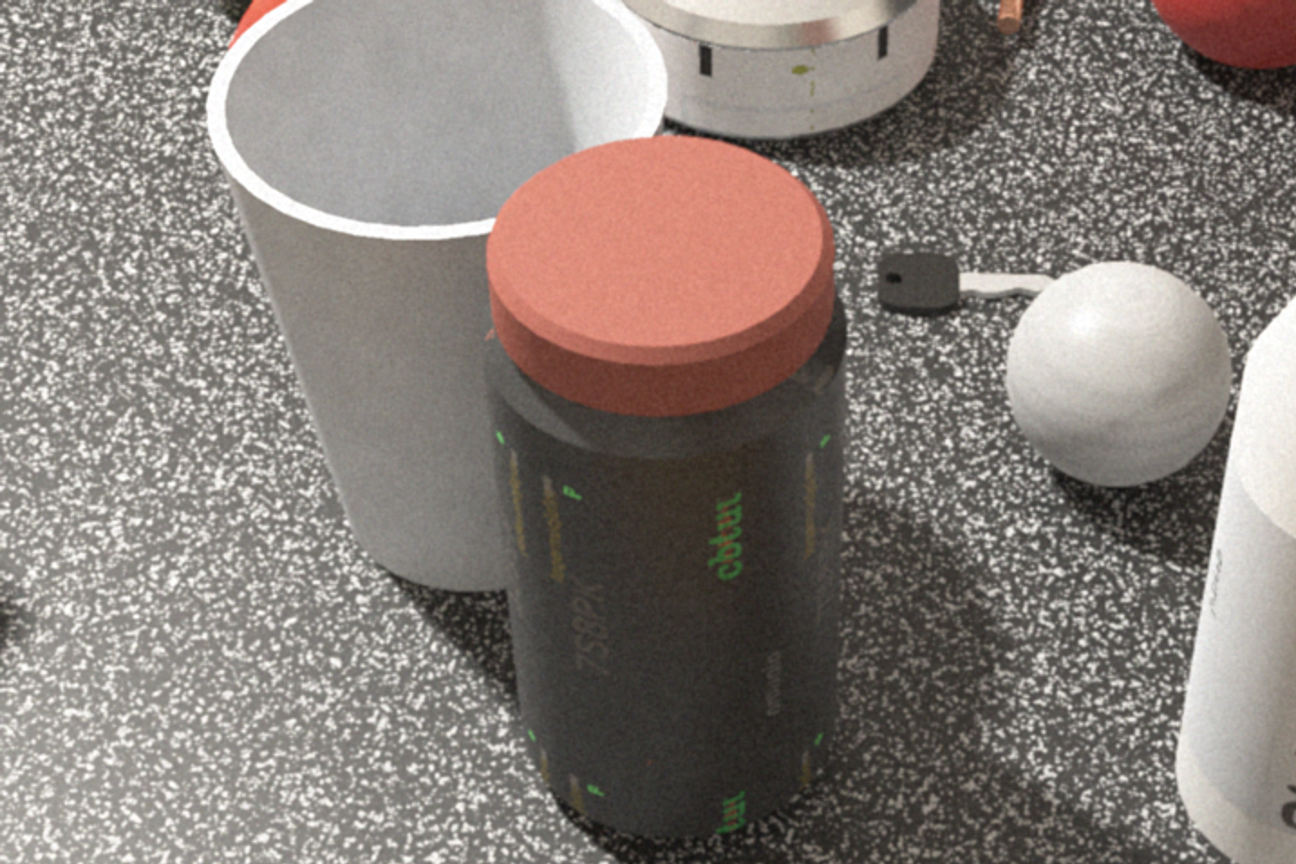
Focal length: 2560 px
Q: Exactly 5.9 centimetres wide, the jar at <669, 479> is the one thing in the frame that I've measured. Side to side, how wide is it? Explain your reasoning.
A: Physical size = 5.9 cm (as stated)
No estimate is needed, so the answer is 5.9 cm.
